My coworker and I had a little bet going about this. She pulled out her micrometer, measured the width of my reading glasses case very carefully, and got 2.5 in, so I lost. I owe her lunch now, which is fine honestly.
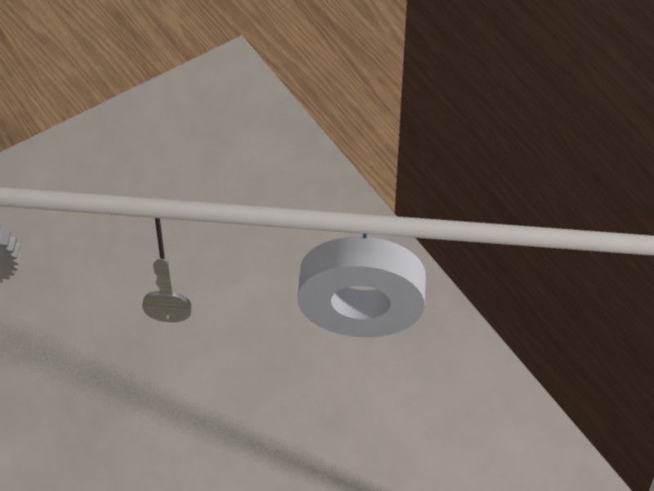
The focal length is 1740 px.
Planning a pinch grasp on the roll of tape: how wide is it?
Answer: That'd be about 2.6 in.
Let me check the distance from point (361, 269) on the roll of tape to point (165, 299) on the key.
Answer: They're about 5.1 in apart.
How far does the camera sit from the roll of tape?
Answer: It's 35.7 in away.
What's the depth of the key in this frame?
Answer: I'd estimate 38.5 in.
